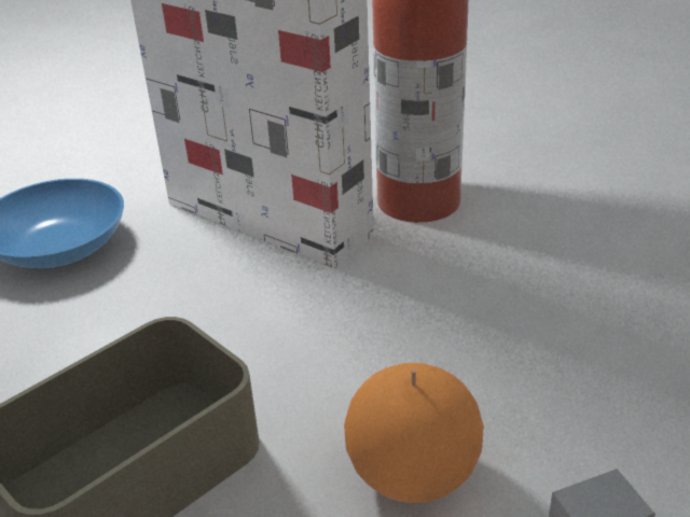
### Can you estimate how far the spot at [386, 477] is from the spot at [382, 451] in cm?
About 1.6 centimeters

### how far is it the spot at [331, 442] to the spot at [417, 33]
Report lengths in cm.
About 31.4 centimeters

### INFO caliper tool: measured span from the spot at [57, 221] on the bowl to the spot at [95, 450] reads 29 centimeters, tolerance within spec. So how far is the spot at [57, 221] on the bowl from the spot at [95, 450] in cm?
29 centimeters

